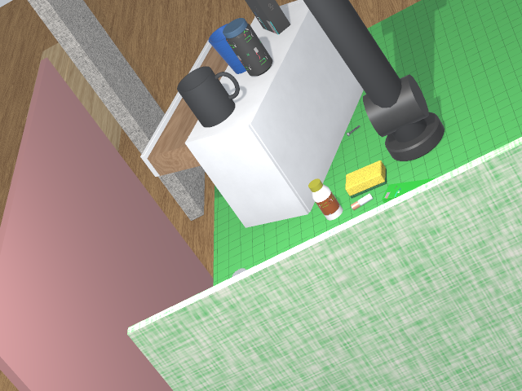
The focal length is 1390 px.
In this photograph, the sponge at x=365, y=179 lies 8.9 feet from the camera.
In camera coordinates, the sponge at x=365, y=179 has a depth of 8.9 feet.
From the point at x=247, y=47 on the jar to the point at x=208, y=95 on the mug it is 0.5 feet.
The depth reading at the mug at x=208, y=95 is 8.9 feet.
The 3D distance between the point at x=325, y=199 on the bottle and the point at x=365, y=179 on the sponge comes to 0.3 feet.
